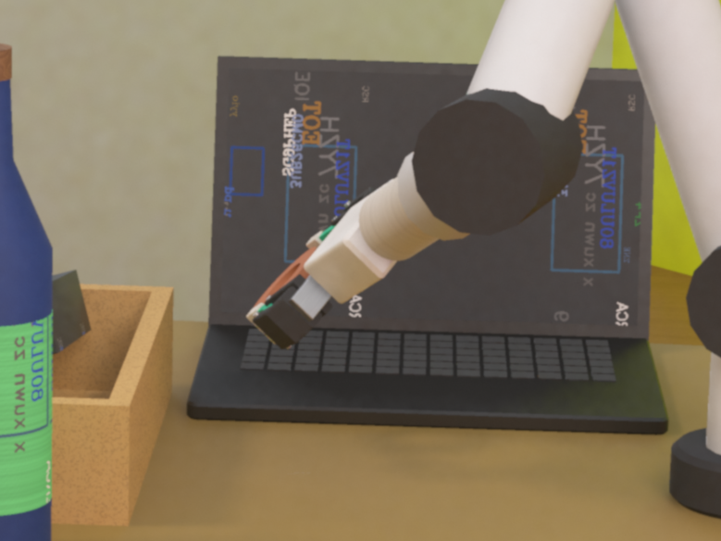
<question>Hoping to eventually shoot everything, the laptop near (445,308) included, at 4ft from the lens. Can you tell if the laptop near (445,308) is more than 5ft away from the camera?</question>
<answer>Yes.</answer>
